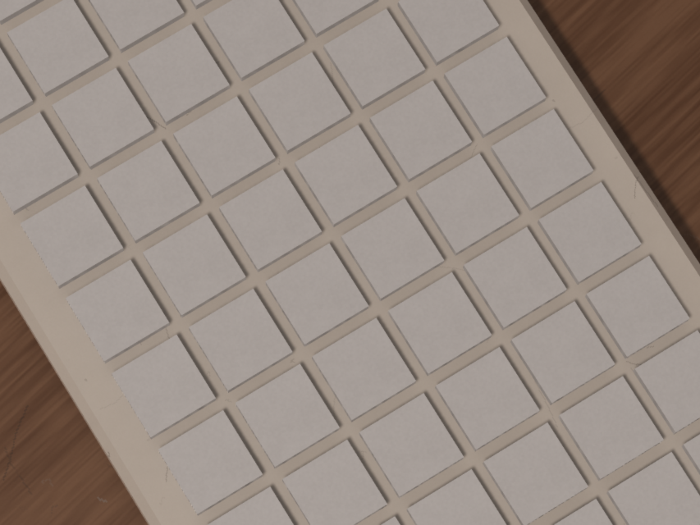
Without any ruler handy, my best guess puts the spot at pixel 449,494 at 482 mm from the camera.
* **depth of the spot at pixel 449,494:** 605 mm
